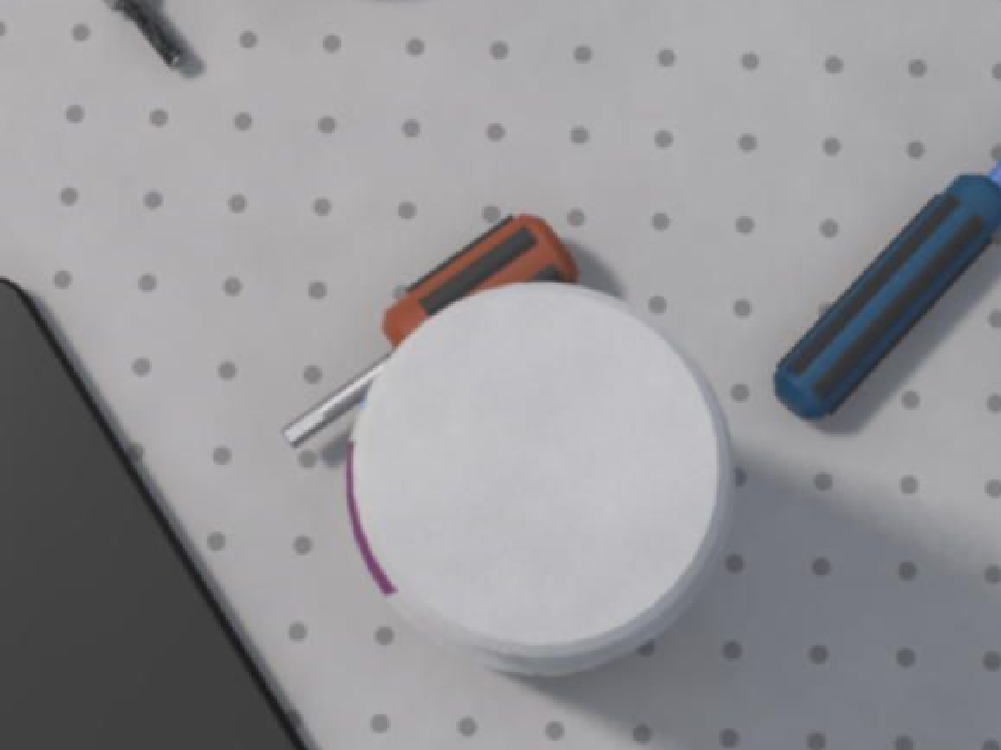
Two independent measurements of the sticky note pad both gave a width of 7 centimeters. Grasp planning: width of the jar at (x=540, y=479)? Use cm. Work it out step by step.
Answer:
Depth ≈ 36.4 cm
Opposite edges: (403, 341), (678, 616)
Size in the image = √((678 − 403)² + (616 − 341)²) = 389 px
Focal length ≈ 2080 px
Actual size = depth × size in the image / focal length = 36.4 × 389 / 2080 = 6.8 cm
